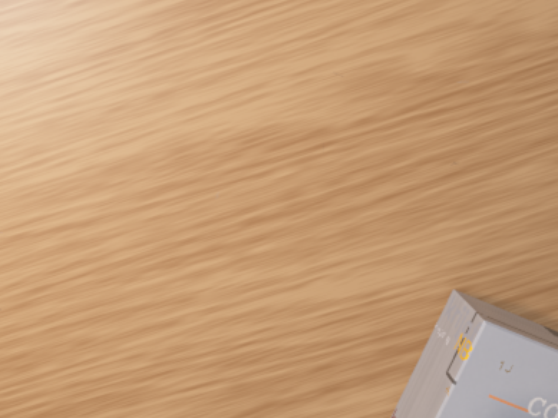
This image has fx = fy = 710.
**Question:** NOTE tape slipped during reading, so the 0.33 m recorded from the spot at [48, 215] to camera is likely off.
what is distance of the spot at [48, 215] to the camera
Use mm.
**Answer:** 256 millimeters

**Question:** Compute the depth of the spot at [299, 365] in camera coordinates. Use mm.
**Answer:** 273 millimeters

